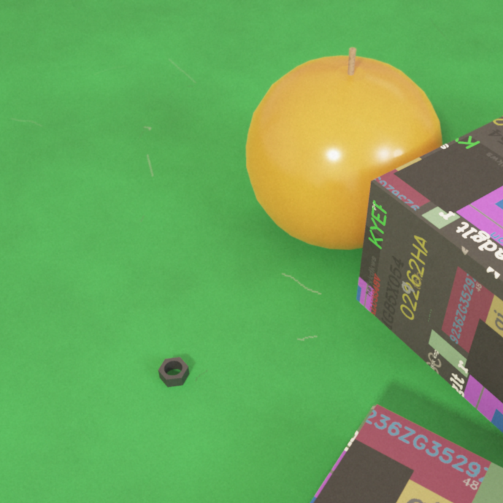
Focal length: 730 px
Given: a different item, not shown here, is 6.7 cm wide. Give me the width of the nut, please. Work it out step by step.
Depth ~ 26.6 cm
Opposite edges: (159, 373), (188, 370)
Size in pixels = sqrt((188 - 159)**2 + (373 - 370)**2) = 29 px
Physical size = depth * size in pixels / focal length = 26.6 * 29 / 730 = 1.1 cm
